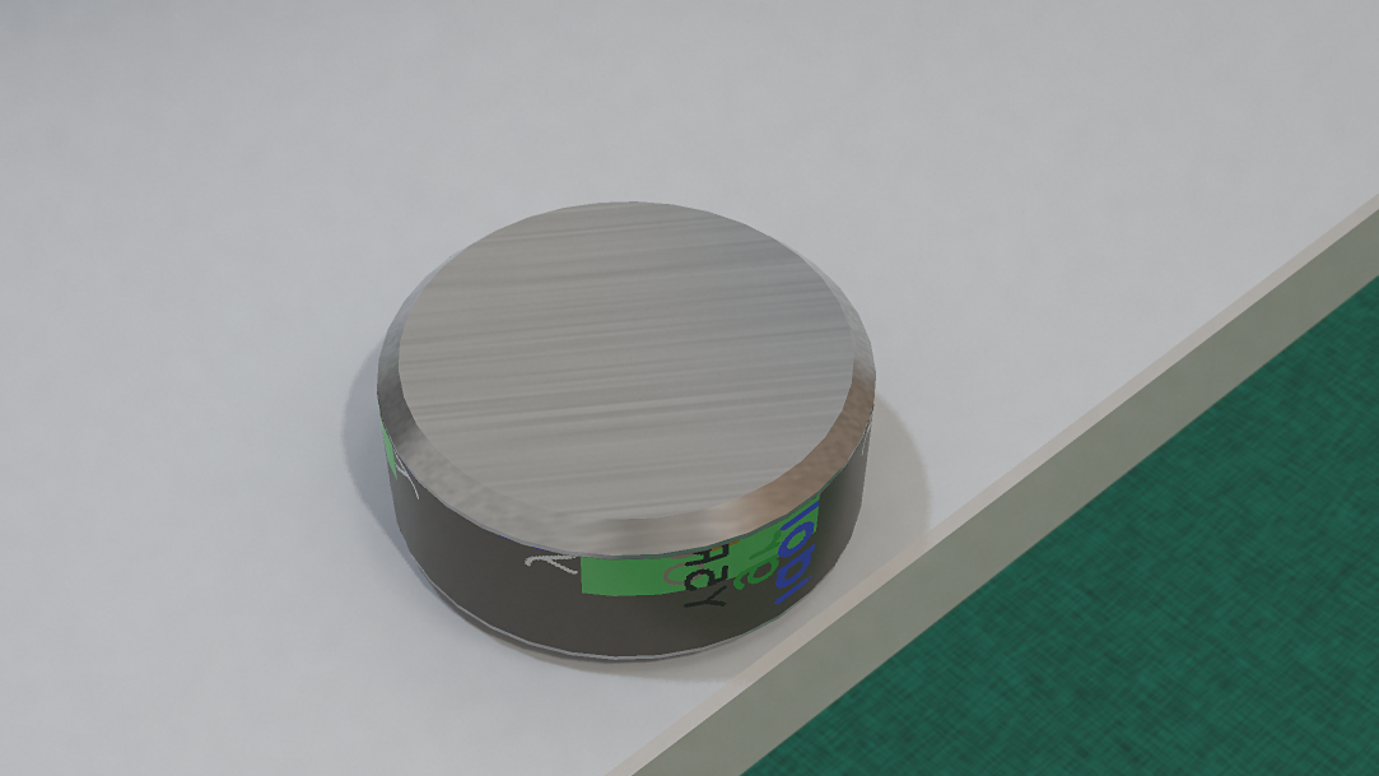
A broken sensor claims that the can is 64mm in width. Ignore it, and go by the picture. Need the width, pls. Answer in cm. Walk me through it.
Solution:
Distance ≈ 32.2 cm
Edge pixels: (382, 430), (870, 430)
Apparent size = 870 − 382 = 488 px
Focal length ≈ 1950 px
True size = distance × apparent size / focal length = 32.2 × 488 / 1950 = 8.1 cm
